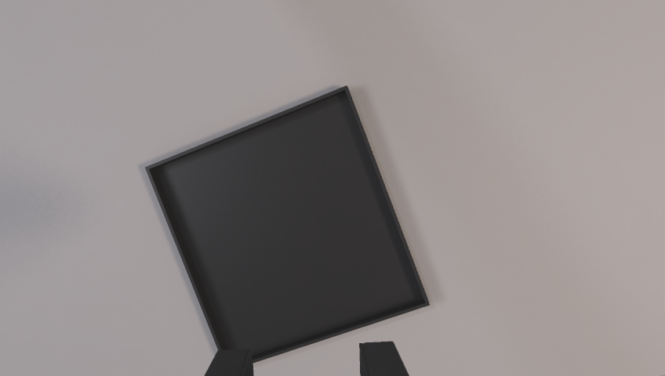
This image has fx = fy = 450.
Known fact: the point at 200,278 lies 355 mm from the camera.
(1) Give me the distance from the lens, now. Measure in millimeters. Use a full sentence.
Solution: The point at 200,278 sits 355 mm from the camera.
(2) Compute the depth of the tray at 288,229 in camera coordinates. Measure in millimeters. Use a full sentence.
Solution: The distance between the lens and the tray at 288,229 is 344 mm.
